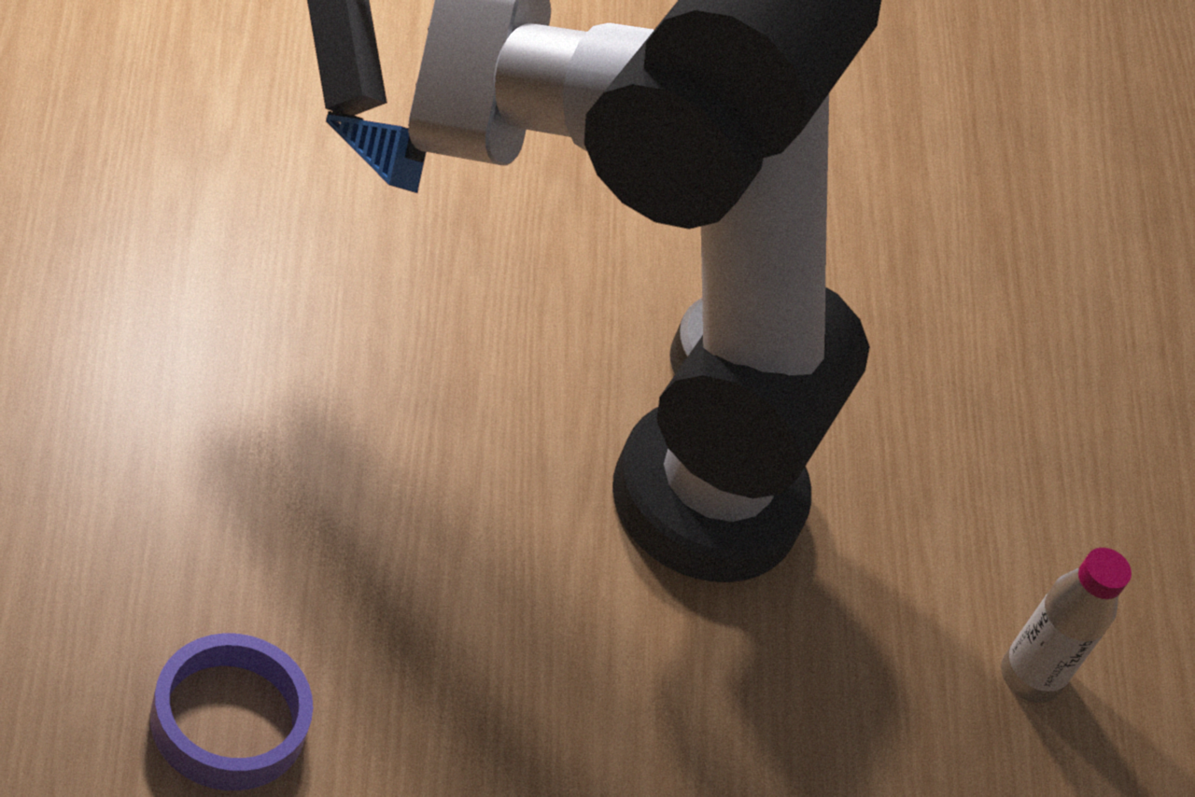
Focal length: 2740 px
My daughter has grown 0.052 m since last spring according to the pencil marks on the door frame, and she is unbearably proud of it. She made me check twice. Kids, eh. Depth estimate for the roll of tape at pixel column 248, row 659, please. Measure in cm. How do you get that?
Real span: about 9.1 cm
Opposite edges: (156, 687), (306, 736)
Span in pixels = sqrt((306 - 156)^2 + (736 - 687)^2) = 158 px
Depth = focal length * real span / span in pixels = 2740 * 9.1 / 158 = 157.8 cm
